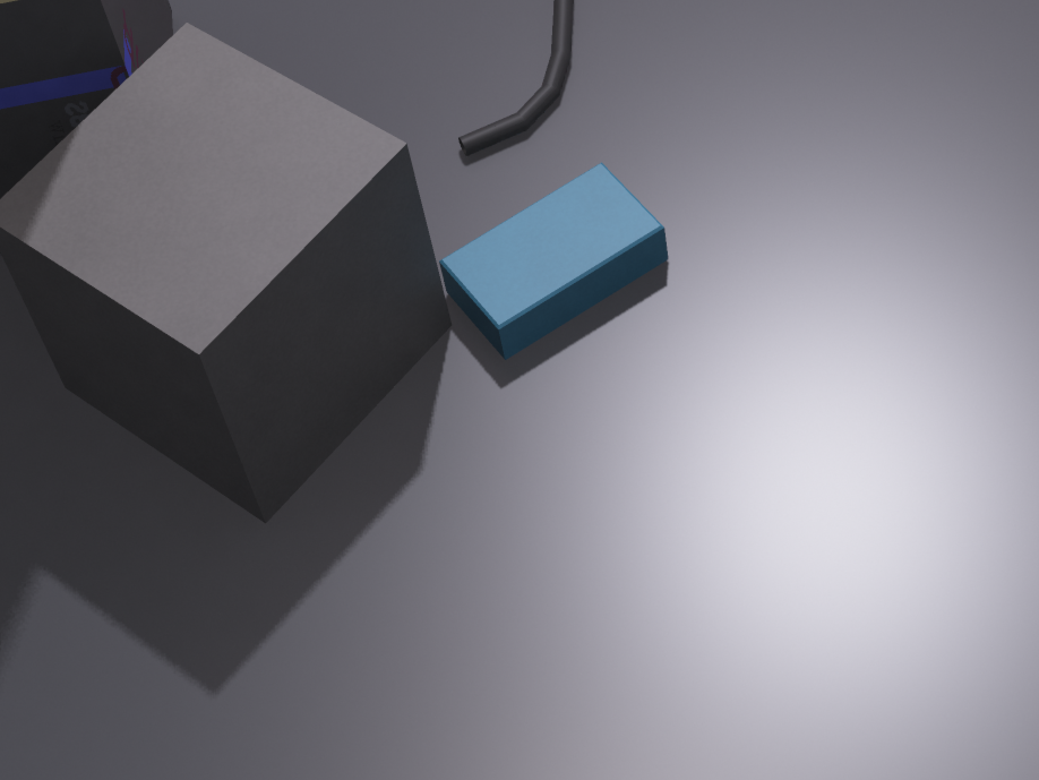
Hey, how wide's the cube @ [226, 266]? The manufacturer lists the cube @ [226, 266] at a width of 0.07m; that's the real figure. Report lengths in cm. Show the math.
Physical span ≈ 7.0 cm, as given
Answer: 7.0 cm
